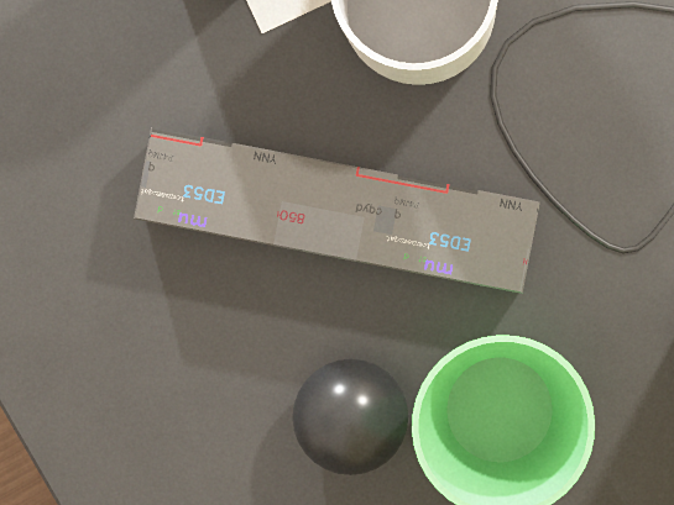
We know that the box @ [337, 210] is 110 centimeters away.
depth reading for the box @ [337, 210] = 110 centimeters
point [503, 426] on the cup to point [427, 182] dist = 13 centimeters
